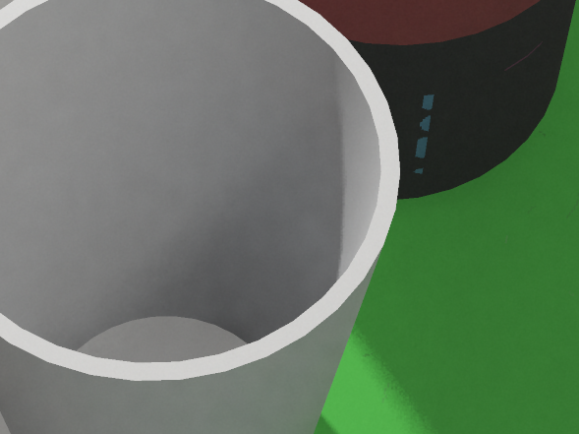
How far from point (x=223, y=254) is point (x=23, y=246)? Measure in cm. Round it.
4 cm
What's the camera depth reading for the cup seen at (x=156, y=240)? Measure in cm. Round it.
44 cm
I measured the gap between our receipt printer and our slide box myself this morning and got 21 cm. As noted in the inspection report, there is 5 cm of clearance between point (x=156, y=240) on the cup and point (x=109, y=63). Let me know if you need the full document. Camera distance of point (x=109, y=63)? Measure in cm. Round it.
38 cm
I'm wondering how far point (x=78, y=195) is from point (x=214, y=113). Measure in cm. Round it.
3 cm
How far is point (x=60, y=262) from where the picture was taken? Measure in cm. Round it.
41 cm
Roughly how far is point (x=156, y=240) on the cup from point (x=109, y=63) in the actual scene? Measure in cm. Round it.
5 cm
